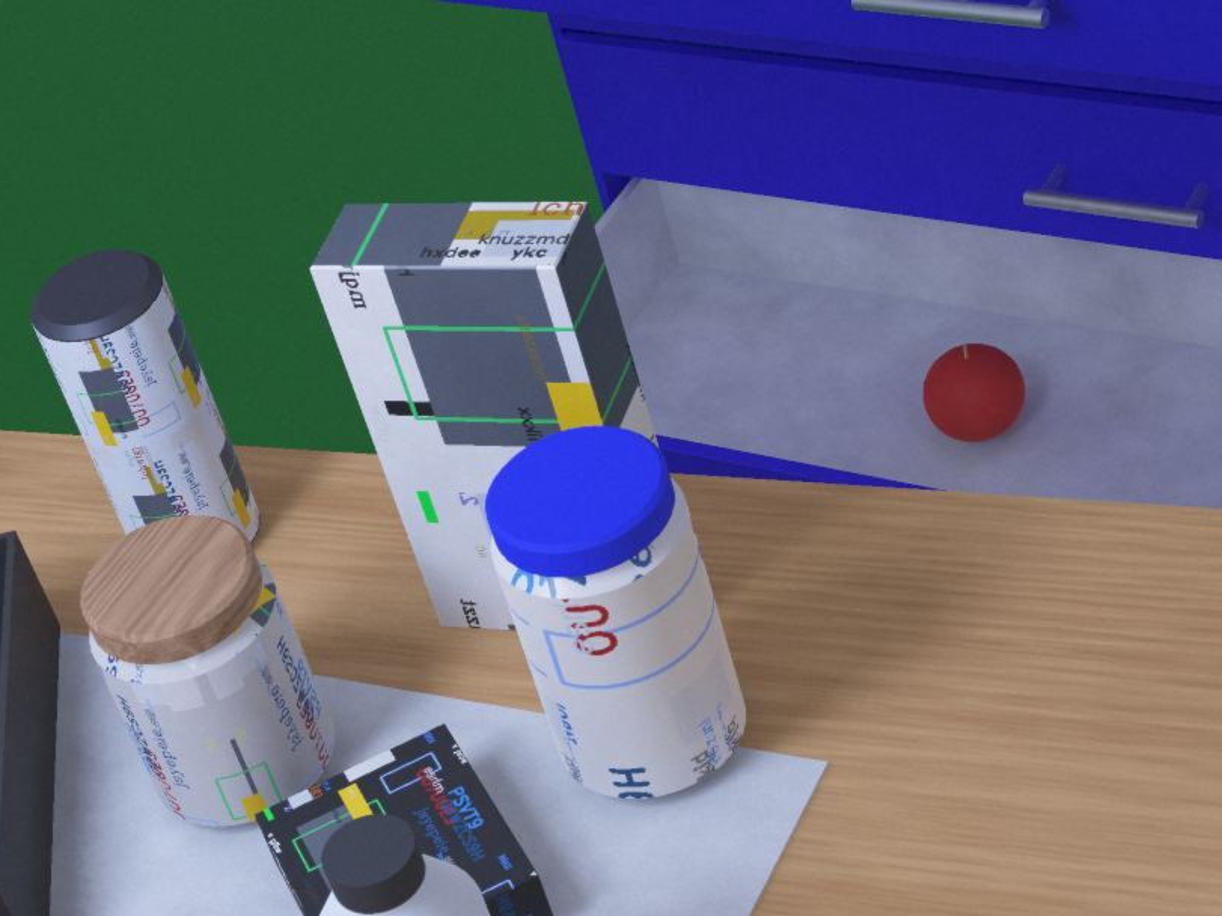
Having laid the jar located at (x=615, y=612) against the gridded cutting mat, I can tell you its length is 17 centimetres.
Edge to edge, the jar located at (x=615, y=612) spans 8.4 centimetres.
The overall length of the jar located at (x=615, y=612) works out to 17 centimetres.
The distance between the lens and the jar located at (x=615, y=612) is 138.2 centimetres.
